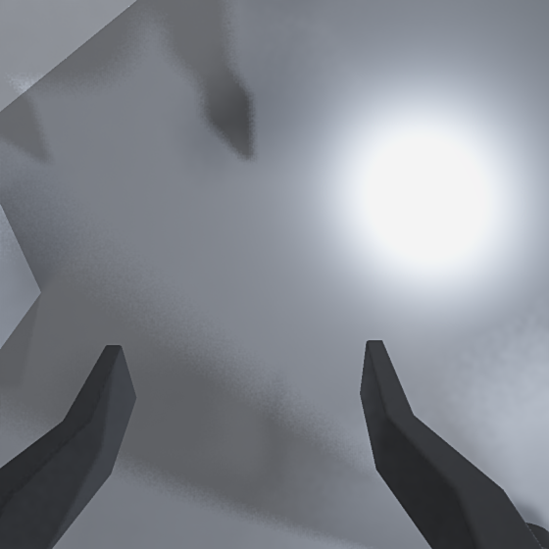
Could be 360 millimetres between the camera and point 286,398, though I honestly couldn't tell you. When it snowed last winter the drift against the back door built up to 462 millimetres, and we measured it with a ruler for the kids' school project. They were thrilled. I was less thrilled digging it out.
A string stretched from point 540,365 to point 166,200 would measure 216 millimetres.
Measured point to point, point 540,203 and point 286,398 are 165 millimetres apart.
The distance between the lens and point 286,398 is 259 millimetres.
